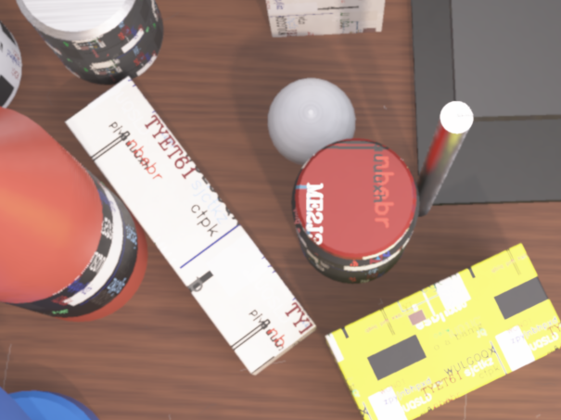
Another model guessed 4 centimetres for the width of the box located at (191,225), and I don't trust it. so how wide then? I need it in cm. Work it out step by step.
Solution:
Depth ≈ 76.3 cm
Endpoints: (160, 248), (222, 201)
Size in pixels = √((222 - 160)² + (248 - 201)²) = 78 px
Focal length ≈ 1210 px
Actual size = depth × size in pixels / focal length = 76.3 × 78 / 1210 = 4.9 cm
